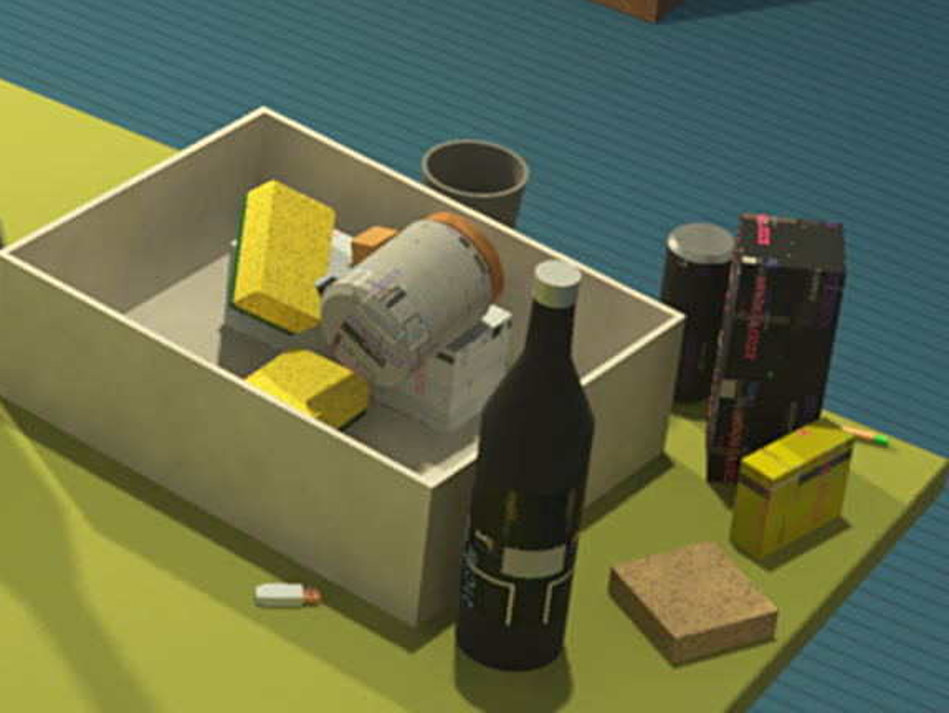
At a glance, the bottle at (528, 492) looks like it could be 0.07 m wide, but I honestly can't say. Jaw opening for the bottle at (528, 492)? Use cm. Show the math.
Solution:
Distance from the camera: about 275.1 cm
Opposite edges: (477, 459), (587, 473)
Span in pixels = sqrt((587 - 477)^2 + (473 - 459)^2) = 111 px
Focal length: about 4130 px
True span = distance from the camera * span in pixels / focal length = 275.1 * 111 / 4130 = 7.4 cm
